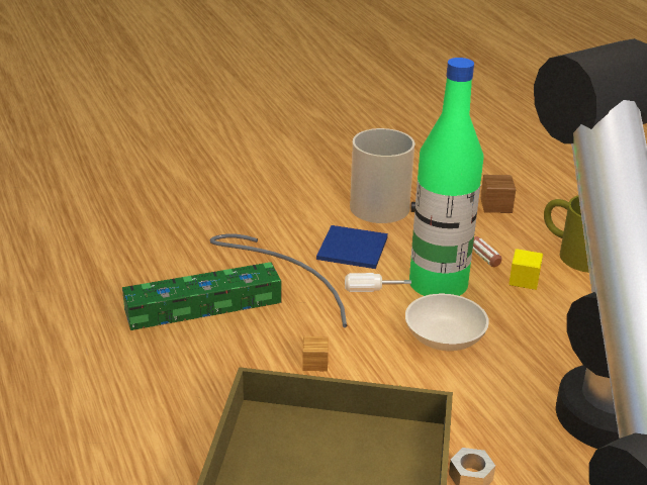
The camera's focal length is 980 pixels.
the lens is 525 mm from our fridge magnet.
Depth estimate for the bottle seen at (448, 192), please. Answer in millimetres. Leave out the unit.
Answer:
1155
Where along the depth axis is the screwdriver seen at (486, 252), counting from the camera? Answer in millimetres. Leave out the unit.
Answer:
1300
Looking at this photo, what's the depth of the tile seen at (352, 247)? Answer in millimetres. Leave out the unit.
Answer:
1323
